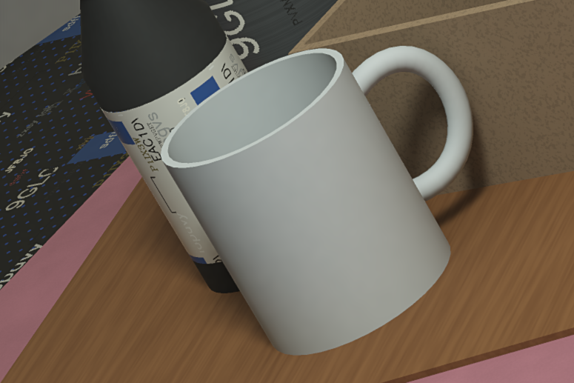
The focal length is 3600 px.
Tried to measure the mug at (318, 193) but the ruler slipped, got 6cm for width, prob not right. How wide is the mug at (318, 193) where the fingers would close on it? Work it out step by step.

Depth ≈ 137.8 cm
Edges: (219, 256), (469, 106)
Apparent size = √((469 − 219)² + (256 − 106)²) = 292 px
Actual size = depth × apparent size / focal length = 137.8 × 292 / 3600 = 11.2 cm
